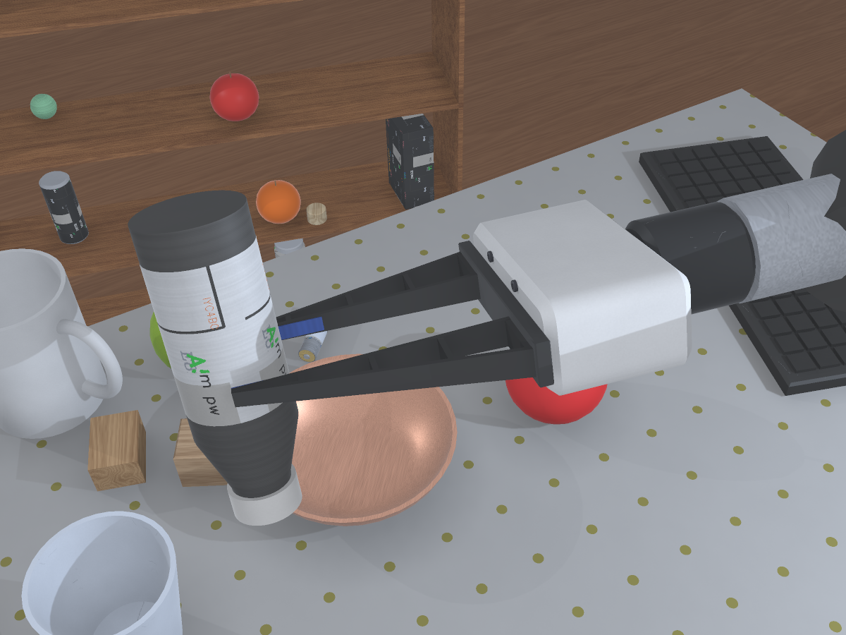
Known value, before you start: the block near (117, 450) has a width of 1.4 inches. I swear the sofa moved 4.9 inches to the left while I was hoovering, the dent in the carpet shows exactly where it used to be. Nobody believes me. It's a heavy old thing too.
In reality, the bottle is 1.6 inches wide.
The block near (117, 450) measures 1.4 inches across.
